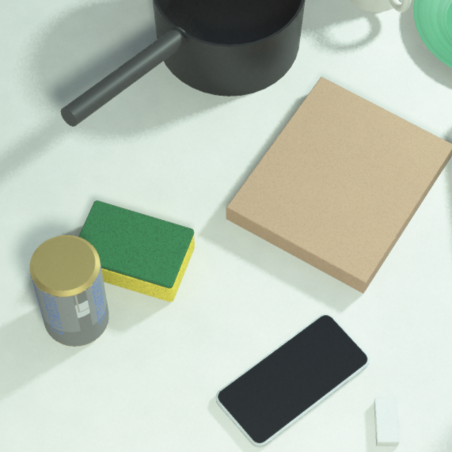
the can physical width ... 6 cm
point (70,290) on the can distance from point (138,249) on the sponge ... 13 cm
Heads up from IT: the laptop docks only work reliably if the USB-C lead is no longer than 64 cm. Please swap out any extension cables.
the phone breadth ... 7 cm
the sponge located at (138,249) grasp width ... 8 cm
